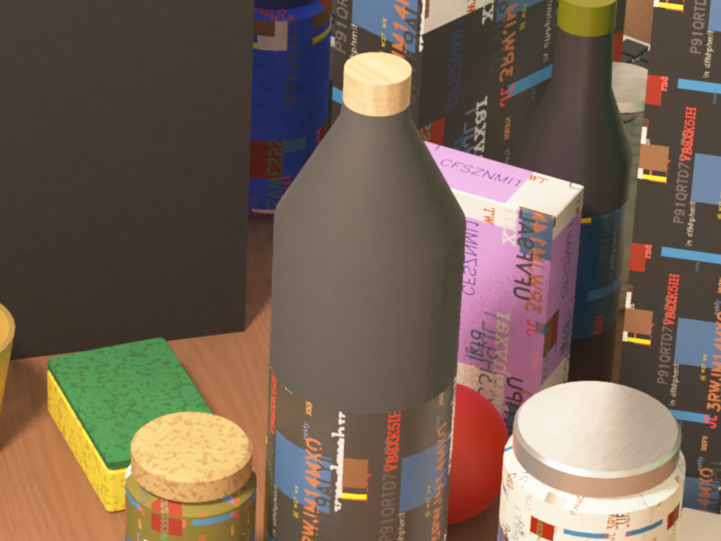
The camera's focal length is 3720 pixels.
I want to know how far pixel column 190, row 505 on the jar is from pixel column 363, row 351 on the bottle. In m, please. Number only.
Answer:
0.12
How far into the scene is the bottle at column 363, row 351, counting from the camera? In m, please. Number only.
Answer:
1.68
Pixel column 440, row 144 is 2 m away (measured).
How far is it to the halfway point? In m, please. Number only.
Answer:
1
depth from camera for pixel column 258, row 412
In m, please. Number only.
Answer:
1.99
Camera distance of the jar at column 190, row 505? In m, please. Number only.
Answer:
1.74
